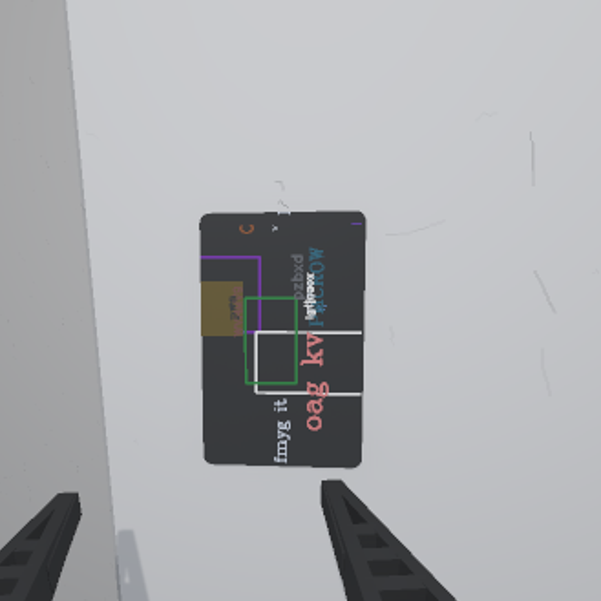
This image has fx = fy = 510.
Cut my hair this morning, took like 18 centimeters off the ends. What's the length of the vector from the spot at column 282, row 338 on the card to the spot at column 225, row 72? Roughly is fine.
9 centimeters

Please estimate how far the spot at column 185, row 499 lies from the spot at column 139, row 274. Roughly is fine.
8 centimeters

